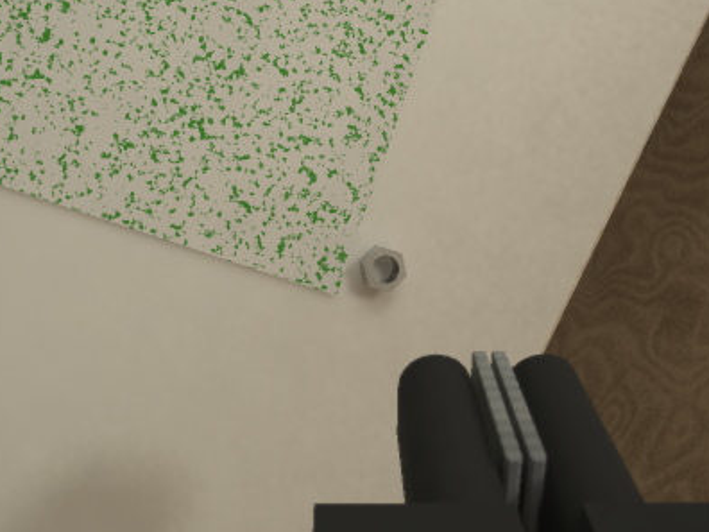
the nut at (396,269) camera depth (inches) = 7
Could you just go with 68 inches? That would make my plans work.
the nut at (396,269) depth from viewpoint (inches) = 7
